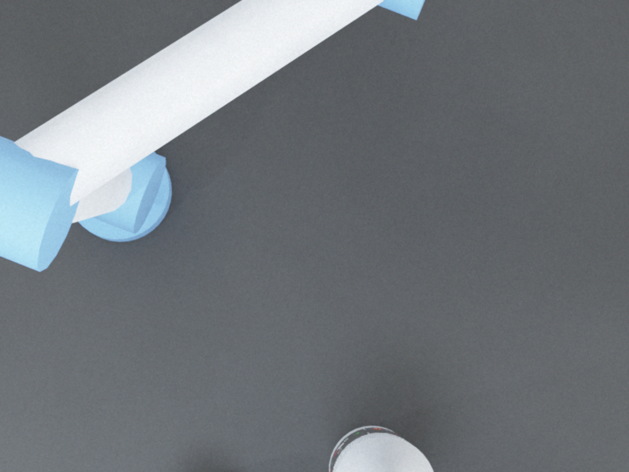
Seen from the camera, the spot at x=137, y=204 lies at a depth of 50.6 inches.
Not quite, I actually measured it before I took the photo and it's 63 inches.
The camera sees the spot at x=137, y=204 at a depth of 63 inches.
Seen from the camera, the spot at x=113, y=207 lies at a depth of 61.5 inches.
